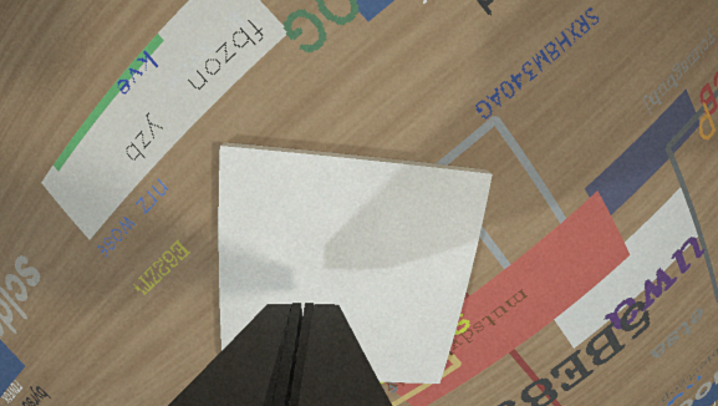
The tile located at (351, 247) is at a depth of 0.111m.
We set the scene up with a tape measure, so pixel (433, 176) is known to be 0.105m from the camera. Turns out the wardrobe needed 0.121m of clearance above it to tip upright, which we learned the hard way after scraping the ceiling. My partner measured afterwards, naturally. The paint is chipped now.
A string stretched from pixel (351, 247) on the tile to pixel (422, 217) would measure 0.02m.
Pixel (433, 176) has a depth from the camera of 0.105m.
